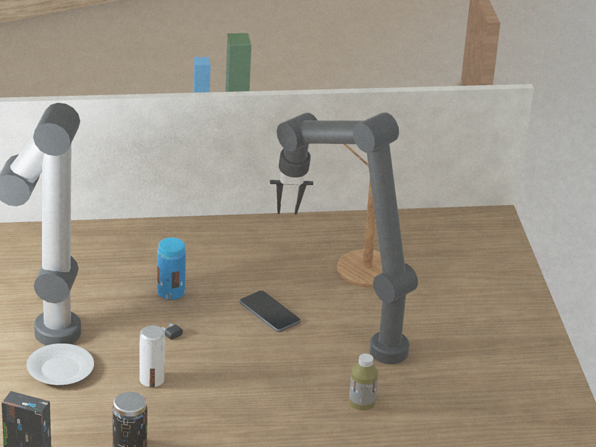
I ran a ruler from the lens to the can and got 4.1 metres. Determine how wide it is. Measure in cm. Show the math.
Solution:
Distance from the camera = 410.0 cm (given)
Edge pixels: (140, 356), (164, 356)
Apparent span = 164 - 140 = 24 px
Focal length ~ 1910 px
Physical span = distance from the camera * apparent span / focal length = 410.0 * 24 / 1910 = 5.2 cm
